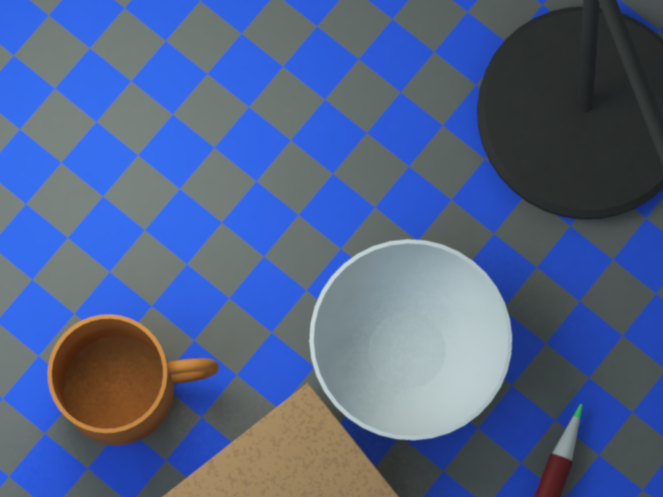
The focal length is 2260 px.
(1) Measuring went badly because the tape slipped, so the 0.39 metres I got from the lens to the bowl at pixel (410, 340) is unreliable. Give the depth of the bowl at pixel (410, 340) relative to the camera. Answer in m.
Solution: The camera sees the bowl at pixel (410, 340) at a depth of 1.74 metres.
